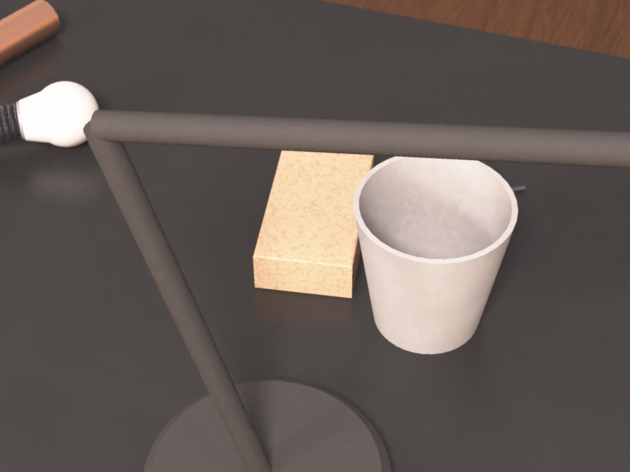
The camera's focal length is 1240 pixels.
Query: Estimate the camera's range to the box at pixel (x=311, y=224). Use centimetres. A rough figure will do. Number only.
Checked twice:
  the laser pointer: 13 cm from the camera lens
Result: 72
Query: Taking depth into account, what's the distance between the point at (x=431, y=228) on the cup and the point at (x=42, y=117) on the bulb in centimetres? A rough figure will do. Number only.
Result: 26
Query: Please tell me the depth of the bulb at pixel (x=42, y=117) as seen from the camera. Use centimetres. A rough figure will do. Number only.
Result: 78
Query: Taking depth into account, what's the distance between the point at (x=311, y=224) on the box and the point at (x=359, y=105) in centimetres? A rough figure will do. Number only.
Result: 15
